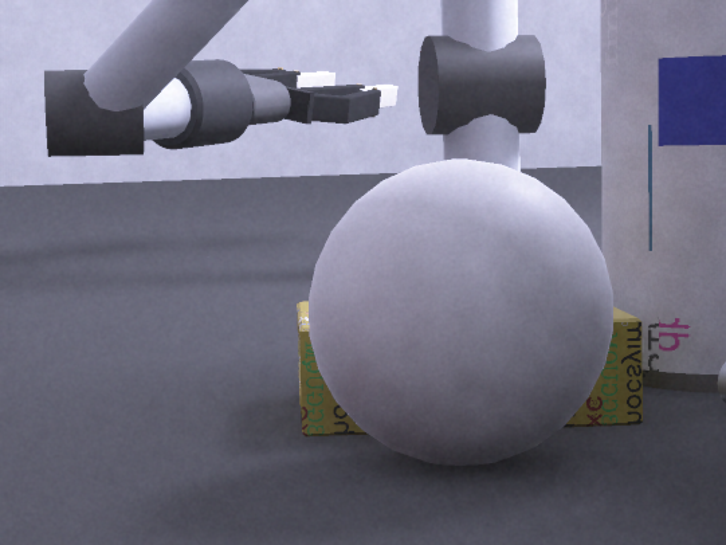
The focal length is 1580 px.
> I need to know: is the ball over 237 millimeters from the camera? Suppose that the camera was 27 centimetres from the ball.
Yes
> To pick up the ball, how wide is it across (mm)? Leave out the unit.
55
